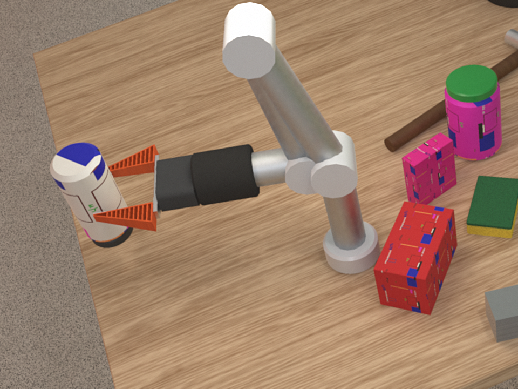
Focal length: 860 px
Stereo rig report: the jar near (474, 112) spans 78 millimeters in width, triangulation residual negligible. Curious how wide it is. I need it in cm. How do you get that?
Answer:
True size ~ 7.8 cm (from the question)
Answer: 7.8 cm
